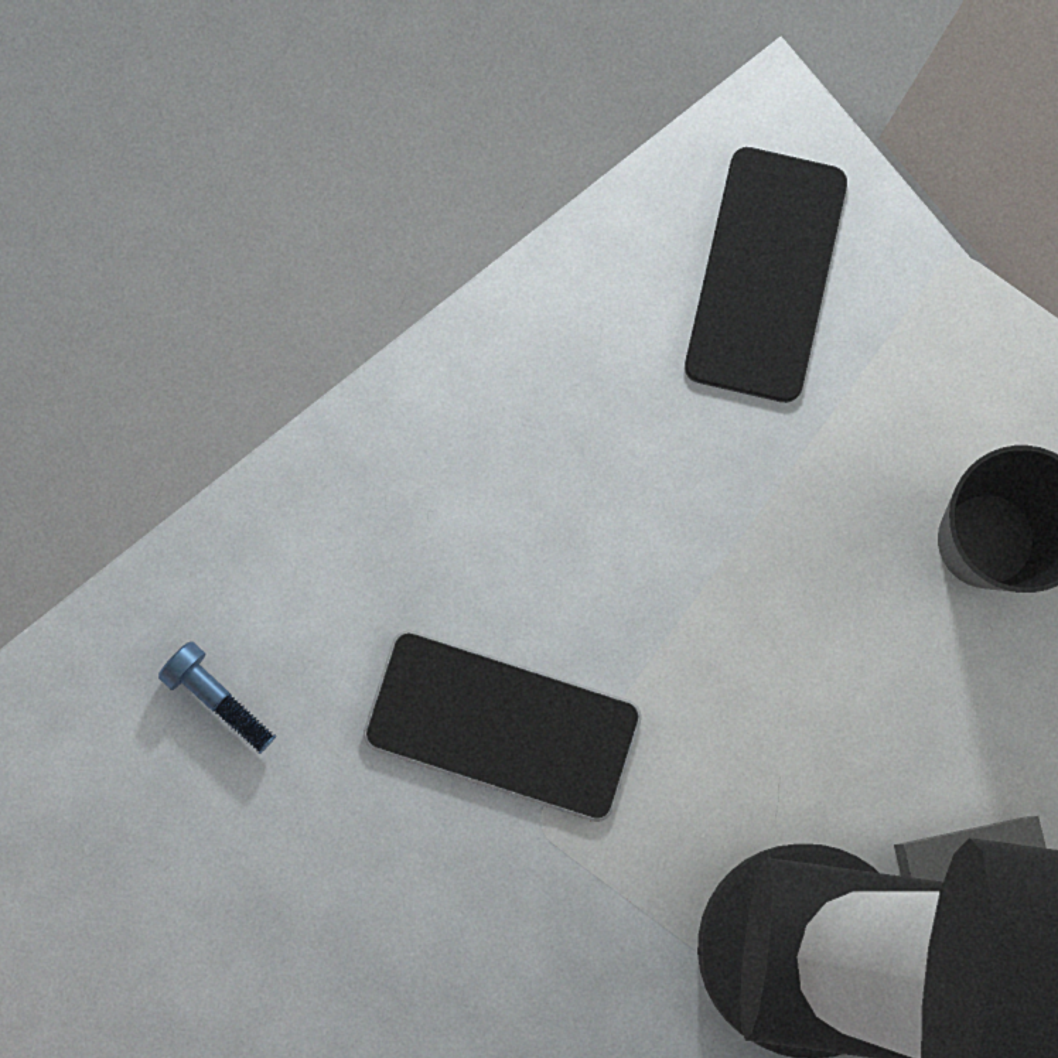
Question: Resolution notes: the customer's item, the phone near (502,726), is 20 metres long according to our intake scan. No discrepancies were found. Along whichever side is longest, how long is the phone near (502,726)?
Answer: Roughly 0.16 metres. The 20 metres figure must have the wrong number or unit.

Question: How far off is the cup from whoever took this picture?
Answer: 1.44 metres

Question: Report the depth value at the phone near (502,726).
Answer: 1.42 metres

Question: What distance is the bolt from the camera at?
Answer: 1.41 metres

